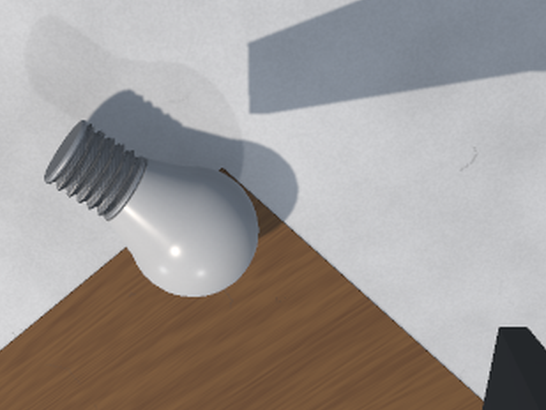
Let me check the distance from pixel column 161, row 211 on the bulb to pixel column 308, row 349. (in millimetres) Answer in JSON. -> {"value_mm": 79}
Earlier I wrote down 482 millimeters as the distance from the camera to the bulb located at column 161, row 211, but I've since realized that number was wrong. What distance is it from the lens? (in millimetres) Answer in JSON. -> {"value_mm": 171}
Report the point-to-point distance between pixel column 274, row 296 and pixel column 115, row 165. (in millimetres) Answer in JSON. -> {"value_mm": 68}
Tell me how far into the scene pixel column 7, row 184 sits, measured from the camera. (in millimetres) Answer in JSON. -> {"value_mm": 195}
